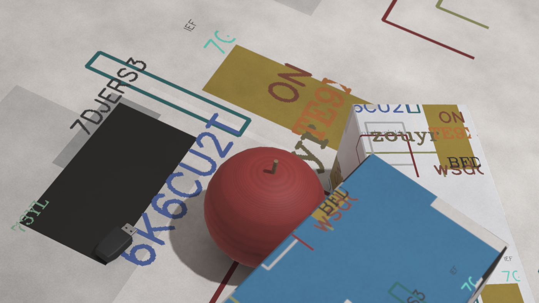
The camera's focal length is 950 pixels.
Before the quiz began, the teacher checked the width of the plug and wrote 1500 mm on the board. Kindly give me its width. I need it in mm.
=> That 1500 mm doesn't fit this picture. I'd estimate 14 mm.
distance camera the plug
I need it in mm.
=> 552 mm
